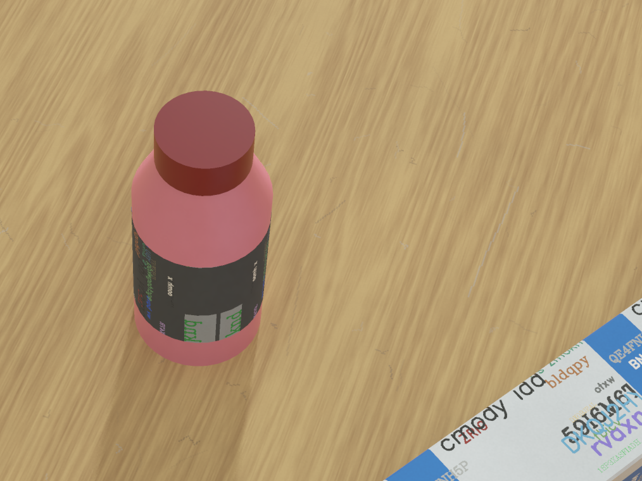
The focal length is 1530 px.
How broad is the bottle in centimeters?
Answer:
about 4.3 cm
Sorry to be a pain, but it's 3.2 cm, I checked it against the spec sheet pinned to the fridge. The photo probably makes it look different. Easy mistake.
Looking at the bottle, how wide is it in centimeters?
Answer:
3.2 cm
